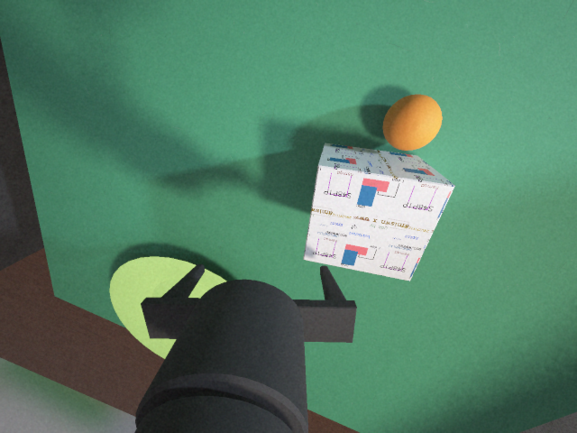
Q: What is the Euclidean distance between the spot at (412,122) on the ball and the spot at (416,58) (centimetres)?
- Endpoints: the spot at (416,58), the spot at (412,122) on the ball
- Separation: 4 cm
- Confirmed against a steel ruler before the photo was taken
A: 4 cm
